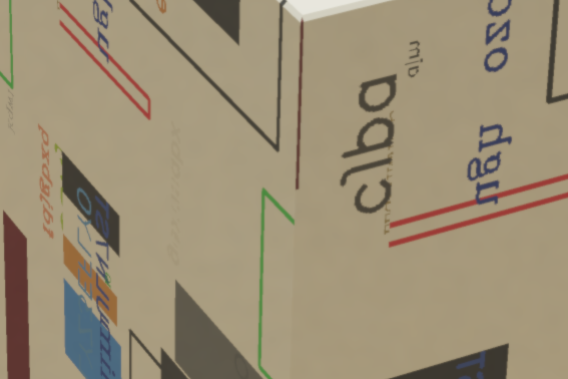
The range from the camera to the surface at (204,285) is 59.8 cm.
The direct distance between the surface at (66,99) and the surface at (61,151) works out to 1.3 cm.
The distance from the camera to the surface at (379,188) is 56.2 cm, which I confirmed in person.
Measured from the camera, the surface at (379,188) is 56.2 cm away.
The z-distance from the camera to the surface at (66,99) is 63.7 cm.
